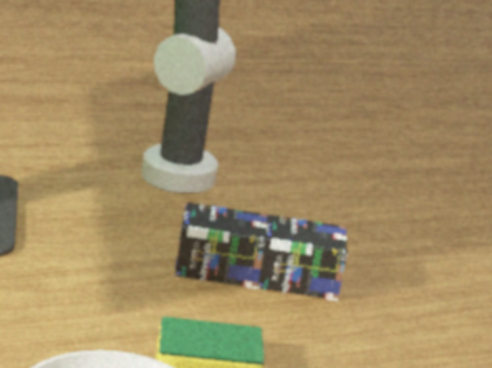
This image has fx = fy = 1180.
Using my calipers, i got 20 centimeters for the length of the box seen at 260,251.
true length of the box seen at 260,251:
20 centimeters
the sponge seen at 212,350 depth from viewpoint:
123 centimeters
